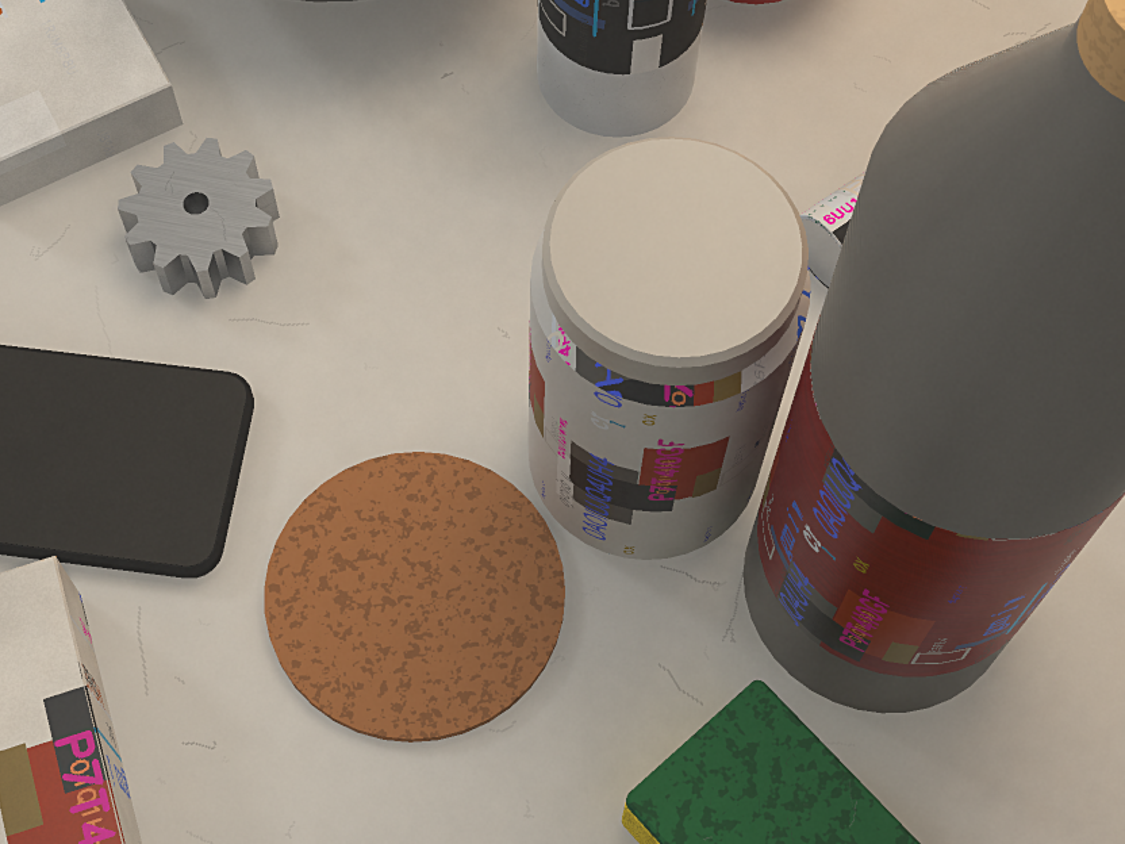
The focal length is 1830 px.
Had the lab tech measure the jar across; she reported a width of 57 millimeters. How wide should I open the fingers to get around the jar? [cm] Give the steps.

True size = 5.7 cm, as given
Answer: 5.7 cm
